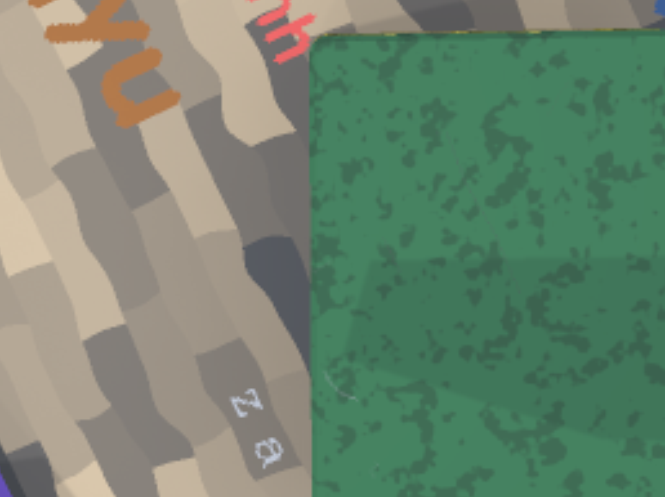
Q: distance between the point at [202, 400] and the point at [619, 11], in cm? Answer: about 10.8 centimeters
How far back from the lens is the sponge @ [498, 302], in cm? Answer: about 19.1 centimeters
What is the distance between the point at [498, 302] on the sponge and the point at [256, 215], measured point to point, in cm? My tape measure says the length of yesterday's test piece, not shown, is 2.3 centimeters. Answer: about 5.3 centimeters
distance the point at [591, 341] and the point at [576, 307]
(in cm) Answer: about 0.6 centimeters
